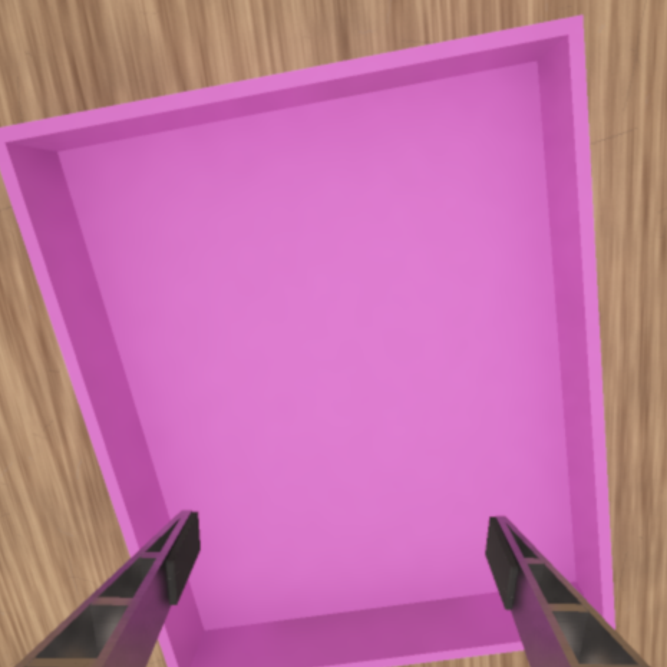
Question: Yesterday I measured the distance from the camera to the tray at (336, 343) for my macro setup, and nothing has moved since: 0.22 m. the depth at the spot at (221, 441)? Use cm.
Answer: ~23.8 centimetres.

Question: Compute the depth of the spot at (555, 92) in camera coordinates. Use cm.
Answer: ~17 centimetres.

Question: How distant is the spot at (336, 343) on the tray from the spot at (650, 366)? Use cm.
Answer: ~15.2 centimetres.

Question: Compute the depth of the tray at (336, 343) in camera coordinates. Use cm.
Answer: 22 centimetres.

